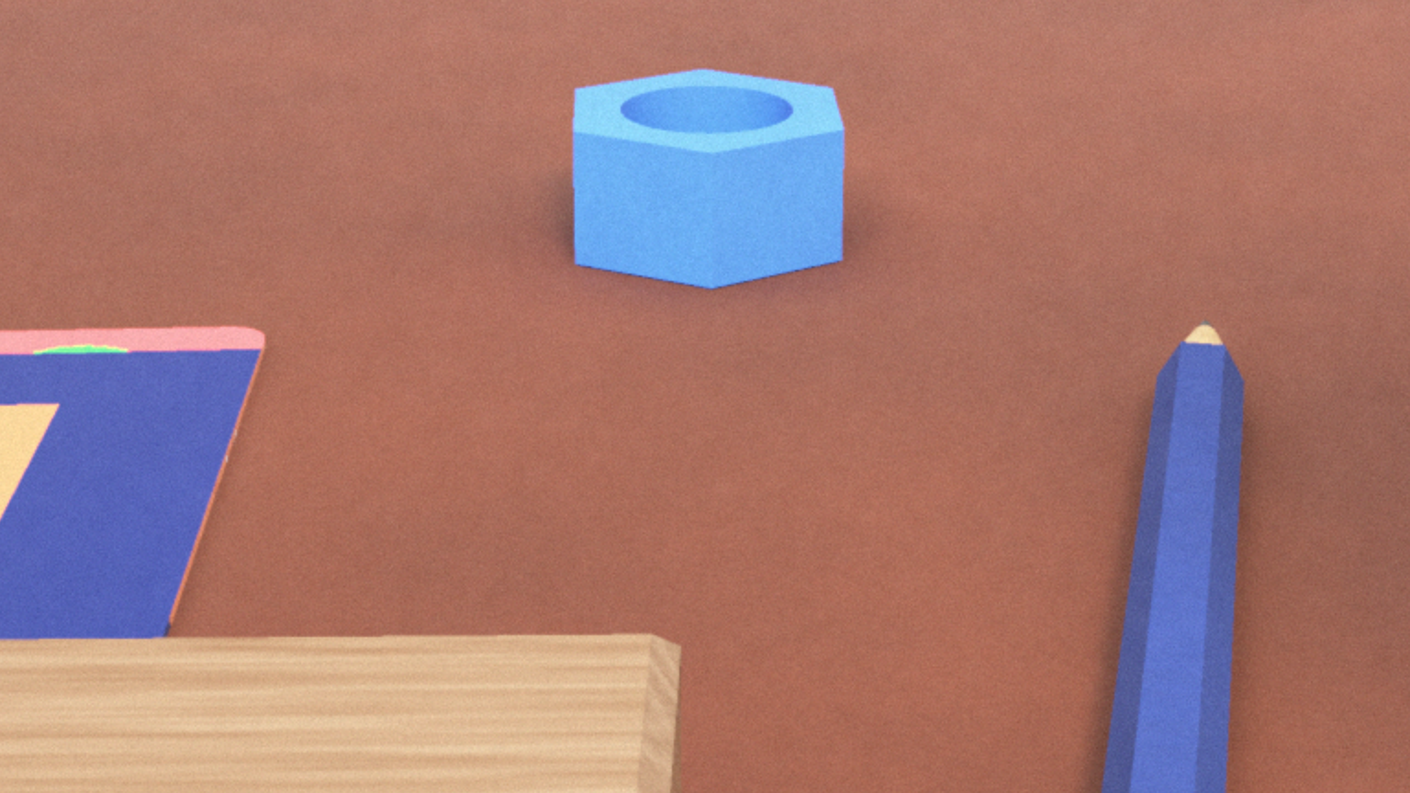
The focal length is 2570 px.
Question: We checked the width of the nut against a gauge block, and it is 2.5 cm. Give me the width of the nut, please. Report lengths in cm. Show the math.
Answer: Real size = 2.5 cm (given)
Answer: 2.5 cm
